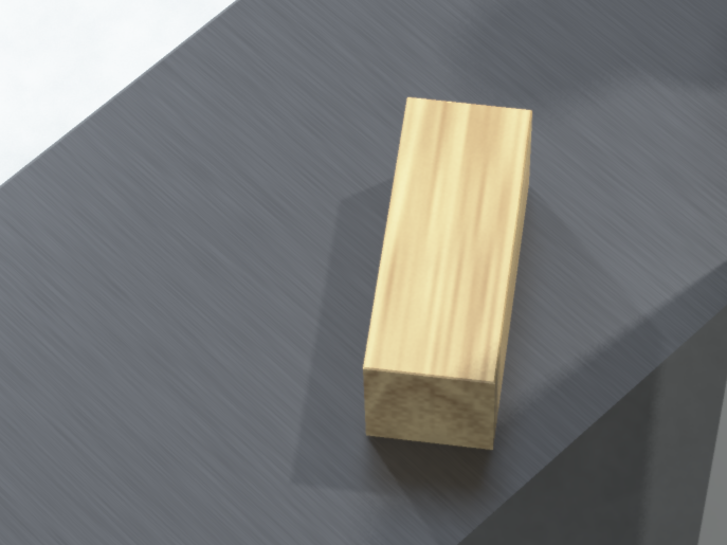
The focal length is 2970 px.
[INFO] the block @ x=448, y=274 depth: 776 mm
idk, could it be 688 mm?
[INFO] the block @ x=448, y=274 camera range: 776 mm
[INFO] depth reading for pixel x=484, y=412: 773 mm
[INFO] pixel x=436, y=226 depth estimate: 784 mm
